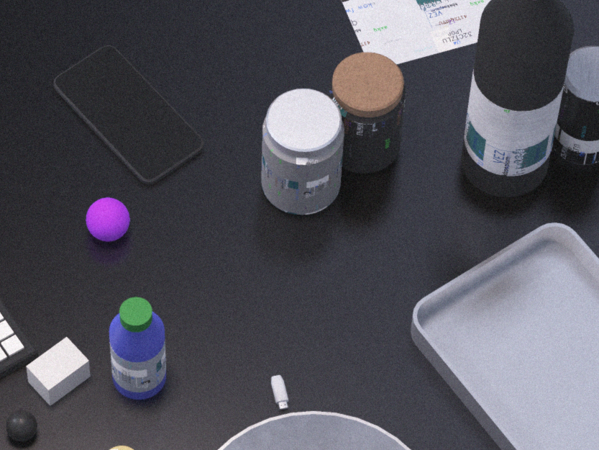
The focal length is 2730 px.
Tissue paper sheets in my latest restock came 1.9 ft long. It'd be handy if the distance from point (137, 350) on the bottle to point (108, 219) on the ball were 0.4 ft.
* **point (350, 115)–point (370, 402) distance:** 0.9 ft
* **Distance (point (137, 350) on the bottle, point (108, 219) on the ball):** 0.6 ft
